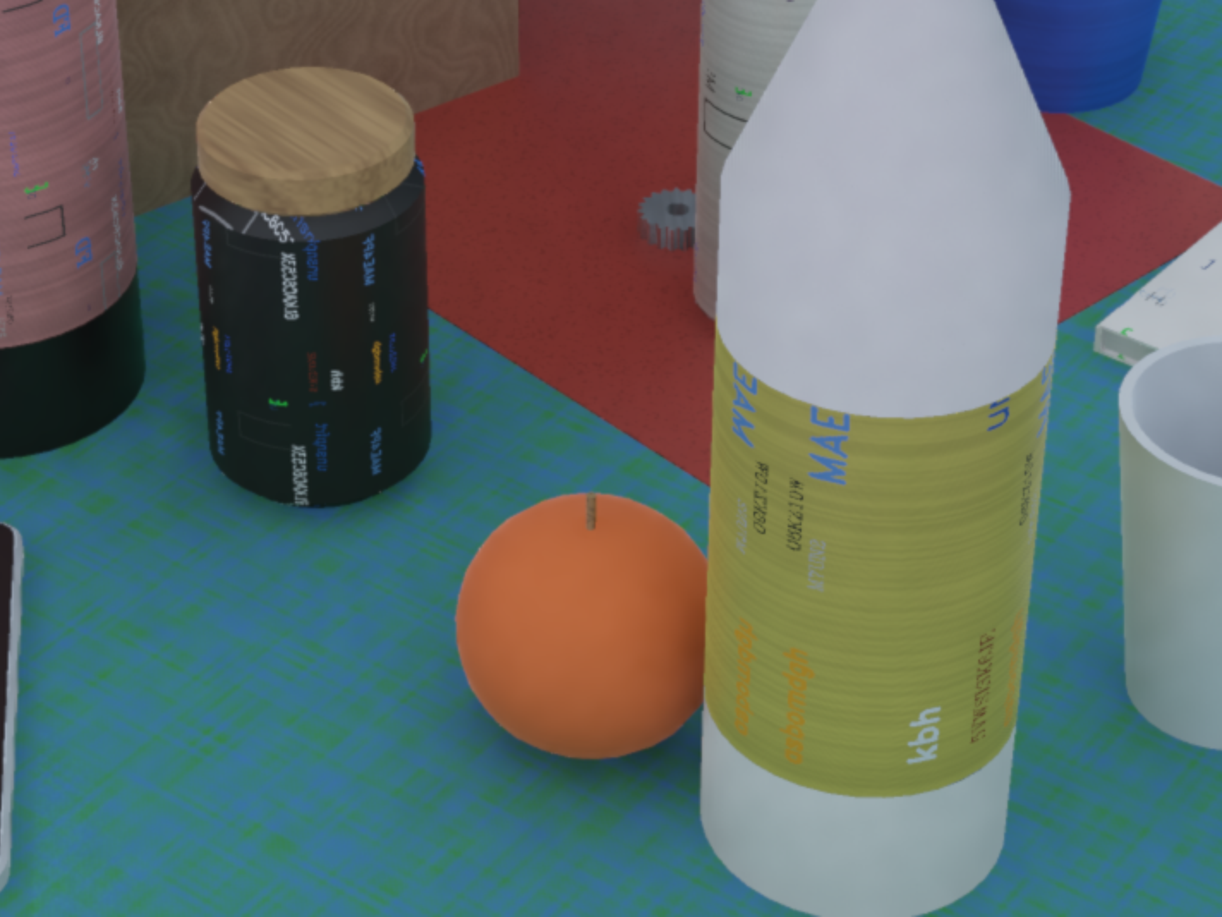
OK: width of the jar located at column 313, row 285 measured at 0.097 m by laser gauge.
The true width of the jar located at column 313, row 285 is 0.097 m.
